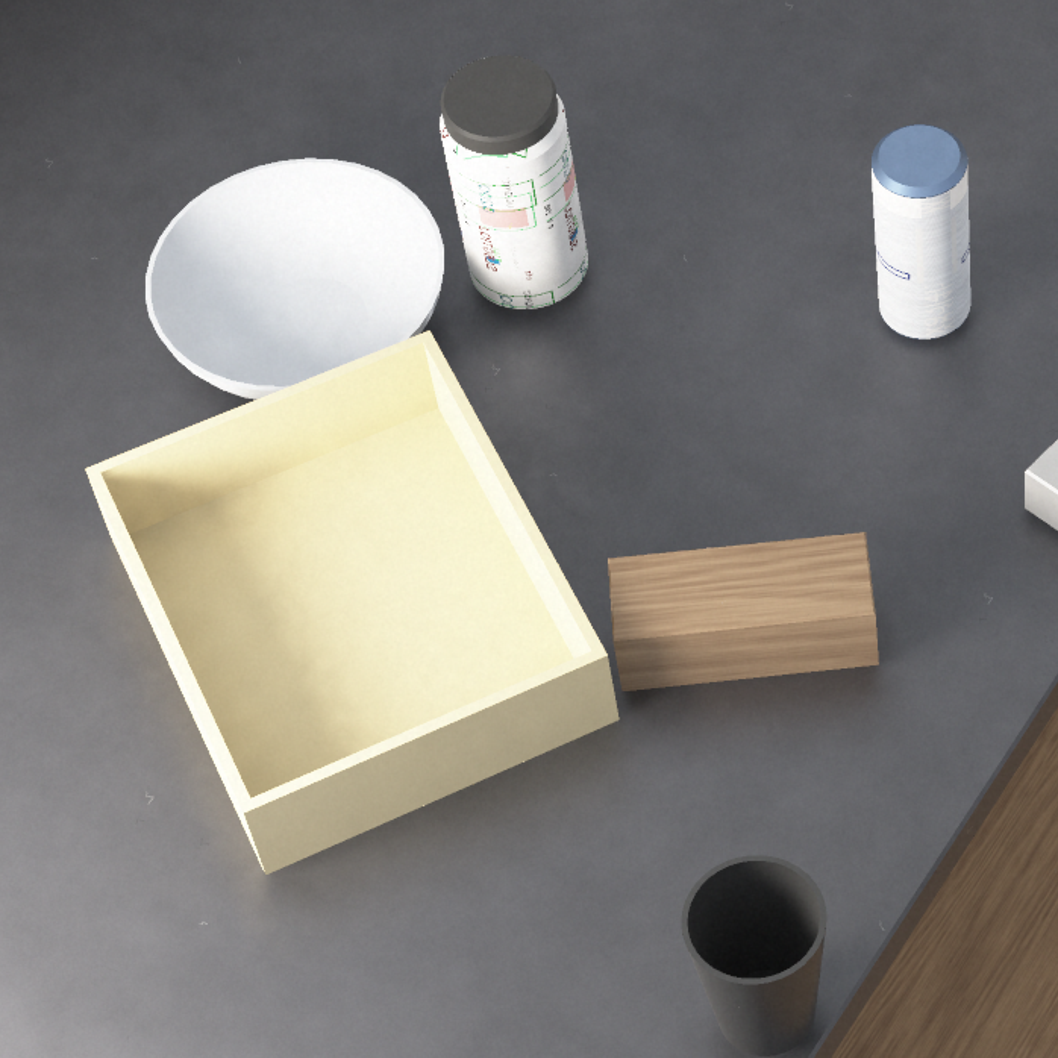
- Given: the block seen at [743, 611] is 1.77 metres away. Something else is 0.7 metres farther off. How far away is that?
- 2.47 metres
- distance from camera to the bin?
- about 1.84 metres
